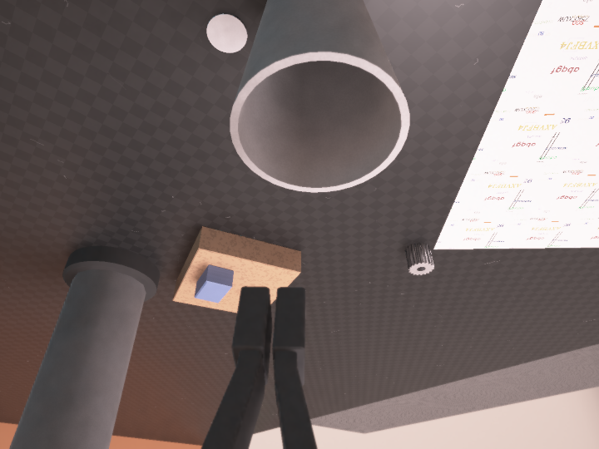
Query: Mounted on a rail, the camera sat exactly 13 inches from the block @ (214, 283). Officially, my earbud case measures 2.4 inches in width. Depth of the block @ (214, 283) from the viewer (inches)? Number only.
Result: 13
